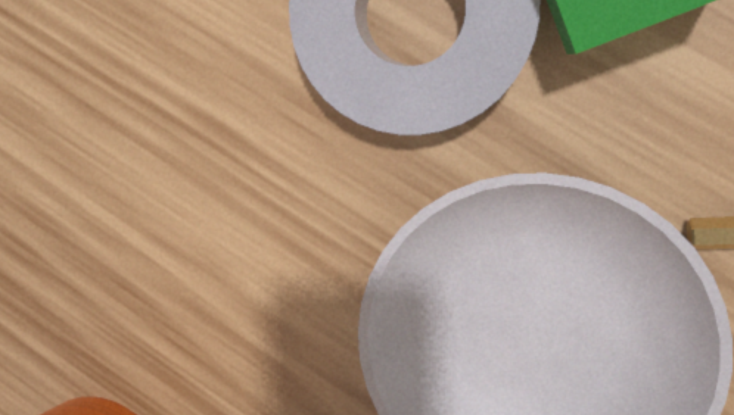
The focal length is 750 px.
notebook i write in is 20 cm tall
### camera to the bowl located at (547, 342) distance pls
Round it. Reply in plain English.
I'd estimate 24 cm.

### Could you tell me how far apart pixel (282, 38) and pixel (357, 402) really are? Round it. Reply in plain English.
About 13 cm apart.

